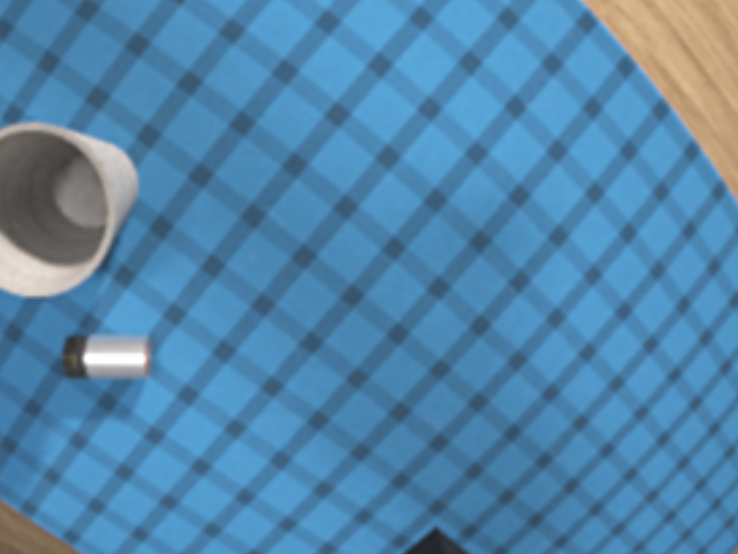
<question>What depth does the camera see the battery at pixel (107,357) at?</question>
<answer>325 mm.</answer>
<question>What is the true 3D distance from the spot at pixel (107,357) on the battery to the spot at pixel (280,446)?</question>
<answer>127 mm.</answer>
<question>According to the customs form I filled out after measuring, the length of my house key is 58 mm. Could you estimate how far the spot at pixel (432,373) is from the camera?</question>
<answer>387 mm.</answer>
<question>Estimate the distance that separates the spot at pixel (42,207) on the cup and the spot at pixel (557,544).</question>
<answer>437 mm.</answer>
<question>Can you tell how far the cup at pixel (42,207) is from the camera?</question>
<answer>300 mm.</answer>
